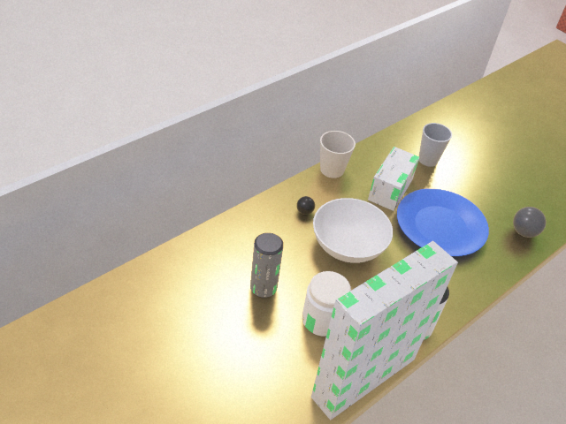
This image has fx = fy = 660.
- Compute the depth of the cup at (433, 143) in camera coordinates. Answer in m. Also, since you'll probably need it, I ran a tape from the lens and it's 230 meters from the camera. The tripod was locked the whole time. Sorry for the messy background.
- That 230 meters doesn't fit this picture. I'd estimate 1.507 meters.
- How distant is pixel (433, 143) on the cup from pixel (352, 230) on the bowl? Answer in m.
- About 0.3 meters.
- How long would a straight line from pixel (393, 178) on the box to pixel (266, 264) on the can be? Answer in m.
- Roughly 0.393 meters.
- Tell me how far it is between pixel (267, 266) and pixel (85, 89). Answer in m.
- Looks like 1.857 meters.
